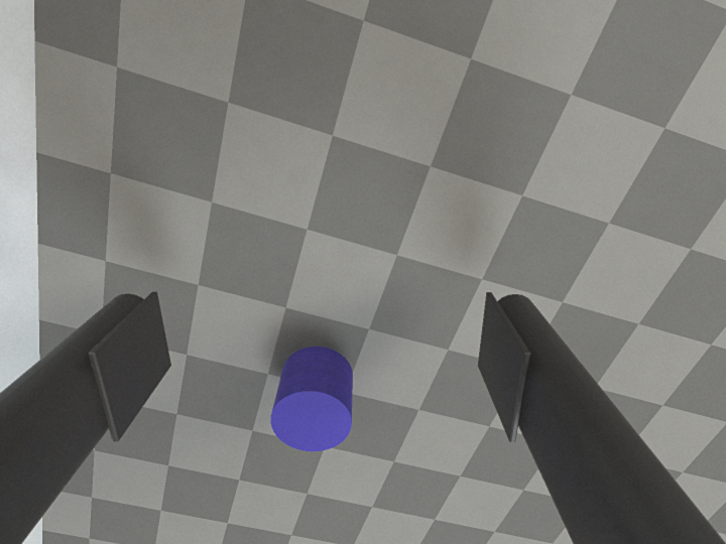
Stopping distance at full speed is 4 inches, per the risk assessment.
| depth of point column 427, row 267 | 5 inches |
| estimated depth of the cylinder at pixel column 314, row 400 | 5 inches |
